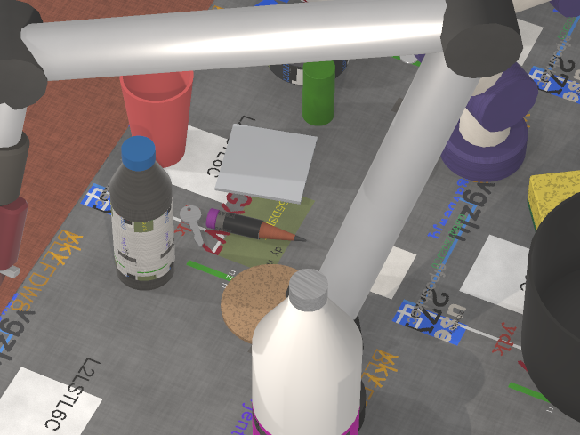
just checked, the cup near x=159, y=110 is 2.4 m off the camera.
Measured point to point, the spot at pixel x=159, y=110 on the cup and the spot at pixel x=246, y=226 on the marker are 0.14 m apart.
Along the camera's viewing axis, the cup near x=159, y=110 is 2.4 m out.
